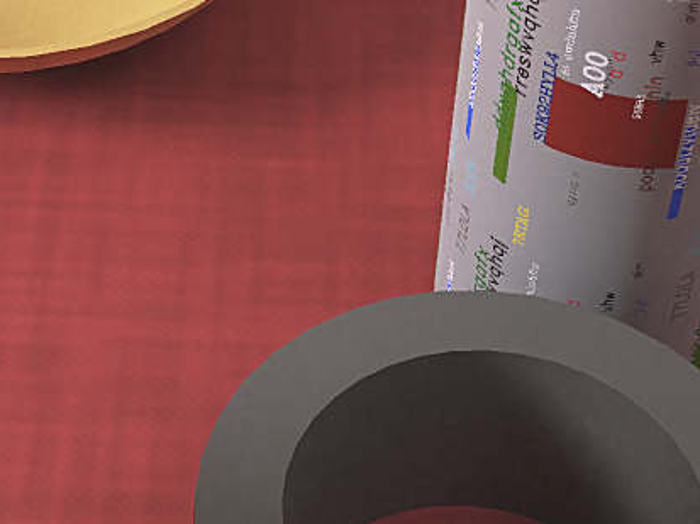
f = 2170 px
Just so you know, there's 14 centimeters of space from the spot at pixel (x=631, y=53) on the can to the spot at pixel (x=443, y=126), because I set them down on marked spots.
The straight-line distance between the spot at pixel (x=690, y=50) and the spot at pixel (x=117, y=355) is 15 centimeters.
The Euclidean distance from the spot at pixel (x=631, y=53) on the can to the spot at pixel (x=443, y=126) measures 14 centimeters.
